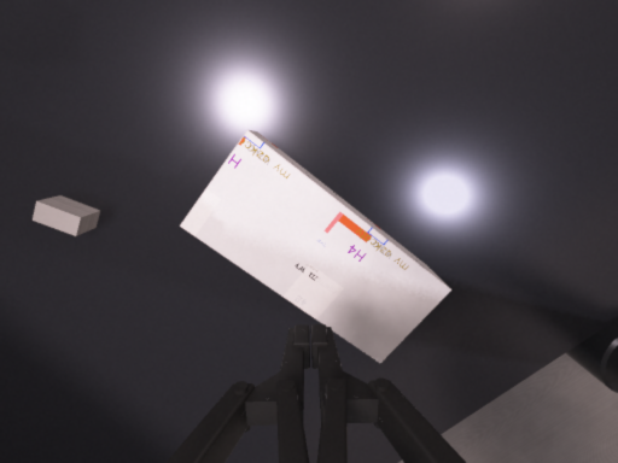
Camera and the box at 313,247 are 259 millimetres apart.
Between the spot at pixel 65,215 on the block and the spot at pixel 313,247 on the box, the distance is 212 millimetres.
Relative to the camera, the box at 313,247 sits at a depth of 259 millimetres.
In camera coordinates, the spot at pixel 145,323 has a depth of 338 millimetres.
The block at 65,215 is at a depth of 276 millimetres.
